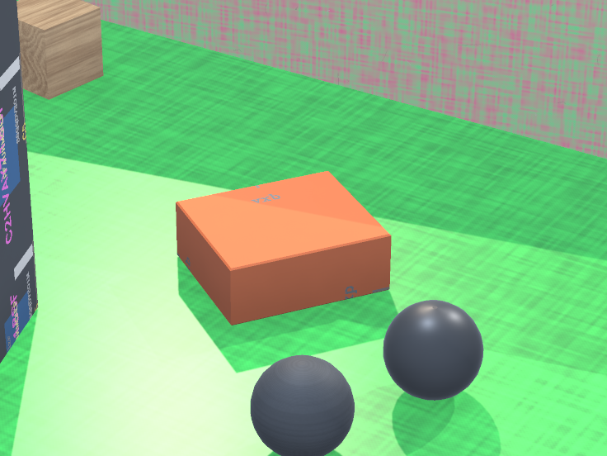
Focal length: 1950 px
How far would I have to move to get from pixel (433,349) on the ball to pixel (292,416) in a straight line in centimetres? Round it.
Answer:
7
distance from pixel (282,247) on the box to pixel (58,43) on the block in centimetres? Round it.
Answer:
26
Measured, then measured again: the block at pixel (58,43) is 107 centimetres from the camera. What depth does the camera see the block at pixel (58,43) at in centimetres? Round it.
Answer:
107
